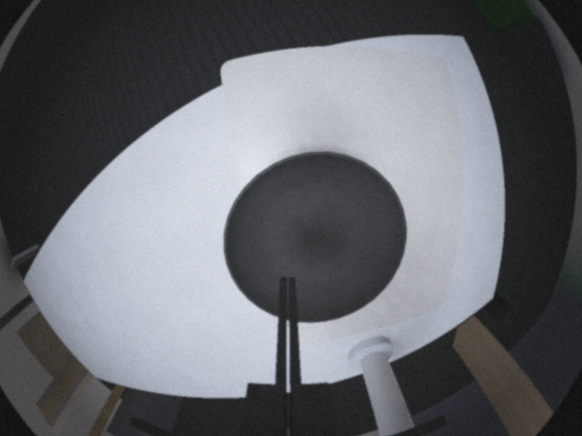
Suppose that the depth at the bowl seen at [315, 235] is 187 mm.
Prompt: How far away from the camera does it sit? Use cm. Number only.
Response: 18.7

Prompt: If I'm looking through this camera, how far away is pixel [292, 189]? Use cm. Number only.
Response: 17

